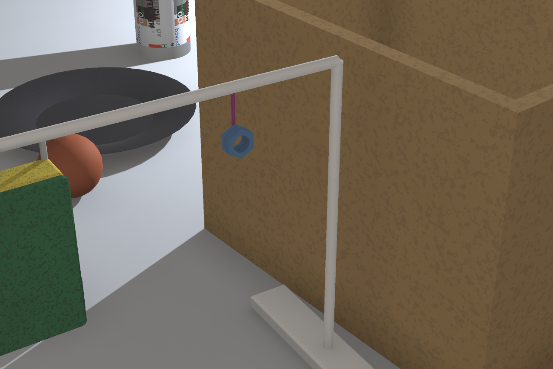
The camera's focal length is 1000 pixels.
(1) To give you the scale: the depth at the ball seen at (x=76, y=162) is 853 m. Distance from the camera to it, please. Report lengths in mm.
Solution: It looks closer to 853 millimetres, so I'd double-check that 853 m.
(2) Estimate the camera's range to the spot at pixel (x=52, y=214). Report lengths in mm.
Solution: 495 millimetres
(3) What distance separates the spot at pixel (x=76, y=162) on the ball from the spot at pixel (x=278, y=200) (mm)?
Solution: 208 millimetres
